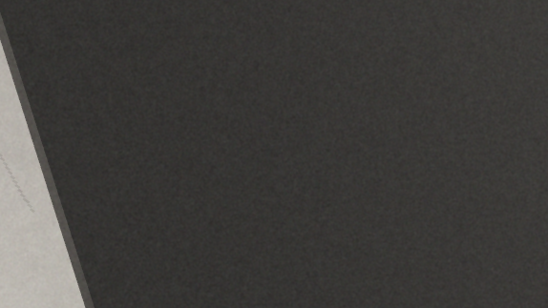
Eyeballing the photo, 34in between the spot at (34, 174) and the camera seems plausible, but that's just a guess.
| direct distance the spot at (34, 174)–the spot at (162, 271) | 10.6in |
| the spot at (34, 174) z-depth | 40in |
